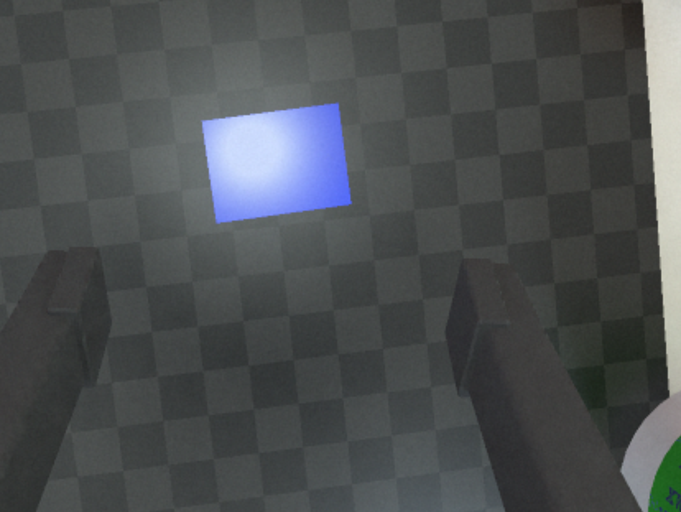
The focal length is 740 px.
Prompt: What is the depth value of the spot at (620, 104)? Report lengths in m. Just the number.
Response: 0.203

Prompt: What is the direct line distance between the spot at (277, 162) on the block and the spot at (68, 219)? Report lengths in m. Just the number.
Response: 0.06

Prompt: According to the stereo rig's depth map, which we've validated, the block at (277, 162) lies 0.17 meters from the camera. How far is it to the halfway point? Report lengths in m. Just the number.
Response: 0.085

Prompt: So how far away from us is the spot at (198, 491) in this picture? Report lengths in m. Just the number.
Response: 0.201

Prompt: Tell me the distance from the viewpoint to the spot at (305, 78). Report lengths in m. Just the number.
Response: 0.189

